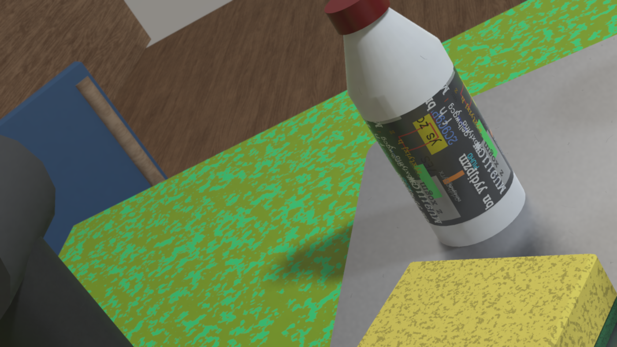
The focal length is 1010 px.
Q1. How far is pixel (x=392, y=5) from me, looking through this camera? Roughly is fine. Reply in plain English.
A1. The camera is separated from pixel (x=392, y=5) by 377 centimeters.

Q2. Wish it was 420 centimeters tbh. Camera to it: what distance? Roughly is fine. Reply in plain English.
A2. The range from the camera to pixel (x=392, y=5) is 377 centimeters.

